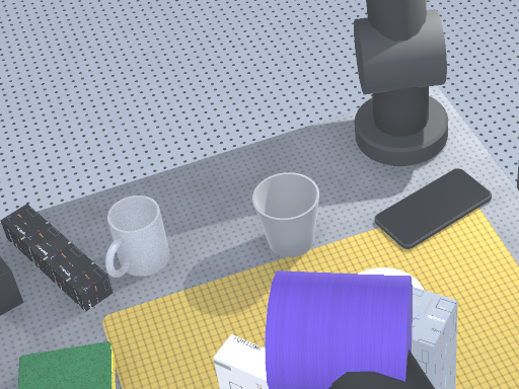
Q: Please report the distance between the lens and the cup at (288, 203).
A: 1.54 m
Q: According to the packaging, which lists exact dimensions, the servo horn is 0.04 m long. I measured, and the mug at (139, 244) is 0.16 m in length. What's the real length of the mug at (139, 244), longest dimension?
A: 0.16 m
